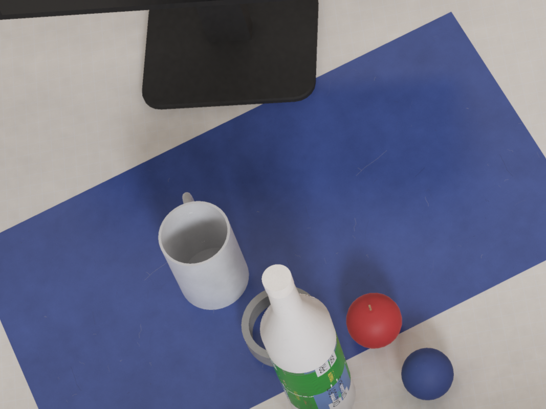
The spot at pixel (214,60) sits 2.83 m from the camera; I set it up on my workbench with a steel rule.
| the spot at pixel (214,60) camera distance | 2.83 m. |
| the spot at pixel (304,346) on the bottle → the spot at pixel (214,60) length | 0.64 m. |
